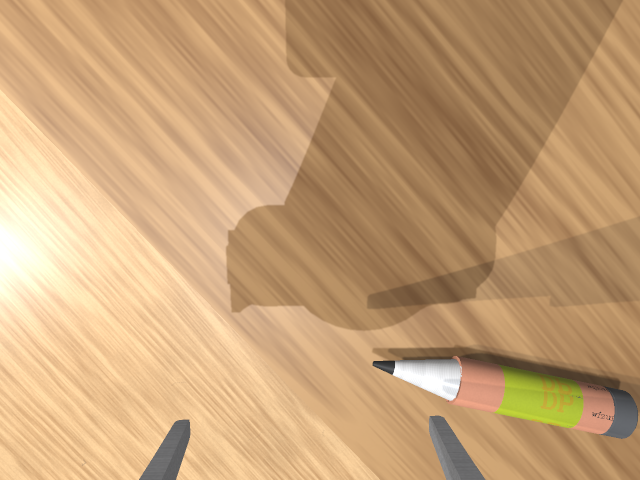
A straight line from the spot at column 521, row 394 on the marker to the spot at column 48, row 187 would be 20 centimeters long.
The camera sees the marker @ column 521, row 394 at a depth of 19 centimeters.
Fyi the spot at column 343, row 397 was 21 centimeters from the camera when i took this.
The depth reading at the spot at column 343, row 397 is 21 centimeters.
